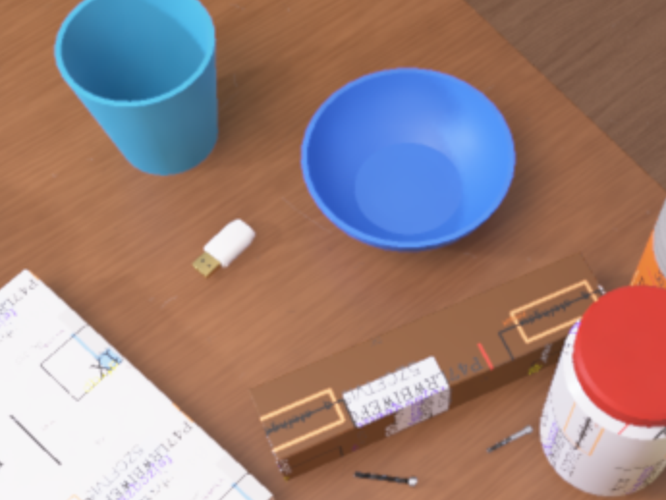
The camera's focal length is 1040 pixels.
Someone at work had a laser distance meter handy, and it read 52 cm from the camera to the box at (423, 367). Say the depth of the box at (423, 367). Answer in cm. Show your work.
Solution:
Distance from the camera = 52.0 cm (from the question)
Answer: 52.0 cm
